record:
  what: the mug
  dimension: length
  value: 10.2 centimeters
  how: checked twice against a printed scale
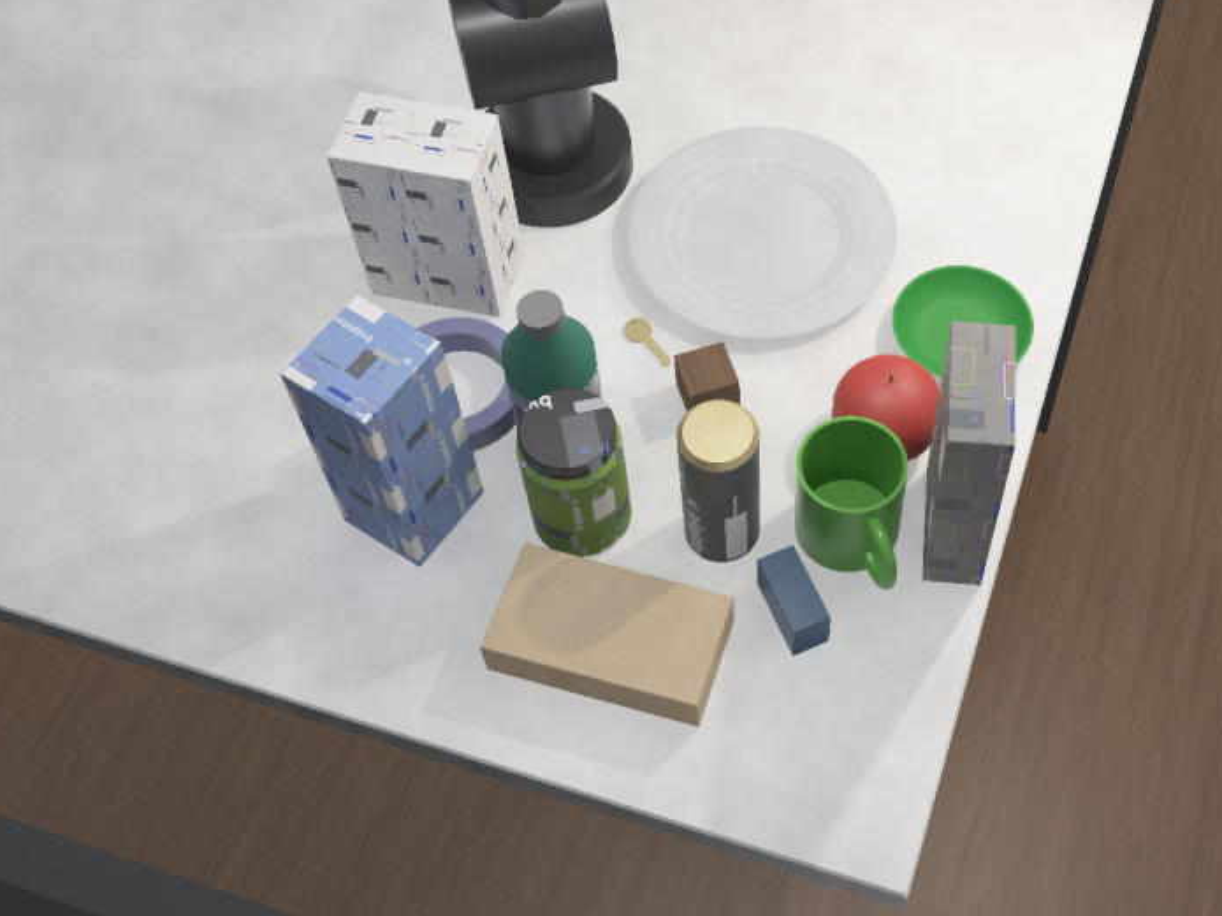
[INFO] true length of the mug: 10.2 centimeters
